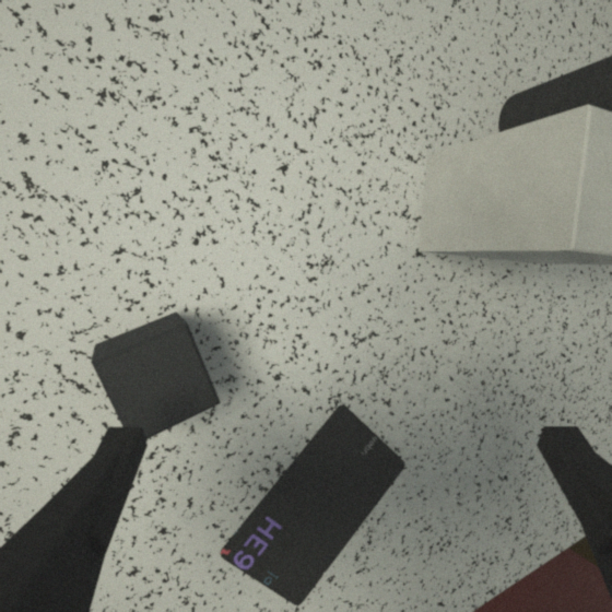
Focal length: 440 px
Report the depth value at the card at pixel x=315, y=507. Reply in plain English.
I'd estimate 0.211 metres.
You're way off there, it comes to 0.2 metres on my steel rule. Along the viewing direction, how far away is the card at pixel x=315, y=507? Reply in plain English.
Based on your figure, 0.2 metres.
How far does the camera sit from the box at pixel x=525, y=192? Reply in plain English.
The depth is 0.153 metres.
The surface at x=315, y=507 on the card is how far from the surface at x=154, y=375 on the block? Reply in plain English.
I get 0.106 metres.
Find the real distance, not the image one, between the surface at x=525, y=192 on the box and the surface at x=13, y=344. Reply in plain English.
0.181 metres
